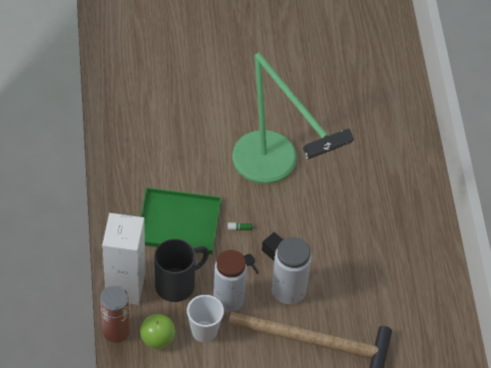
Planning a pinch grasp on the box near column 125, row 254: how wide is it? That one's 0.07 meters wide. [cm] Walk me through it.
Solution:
Physical span = 7.0 cm, as given
There's nothing to calculate: the width is 7.0 cm.
